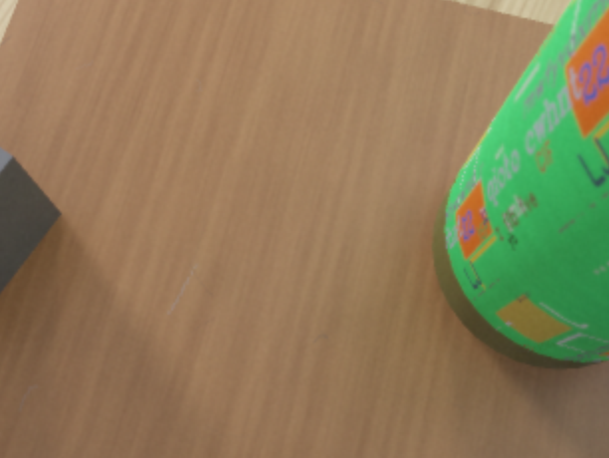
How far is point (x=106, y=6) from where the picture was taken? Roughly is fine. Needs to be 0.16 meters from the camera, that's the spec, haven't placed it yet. 0.21 meters
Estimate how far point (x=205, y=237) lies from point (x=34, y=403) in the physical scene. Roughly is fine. 0.06 meters
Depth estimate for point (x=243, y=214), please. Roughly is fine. 0.19 meters
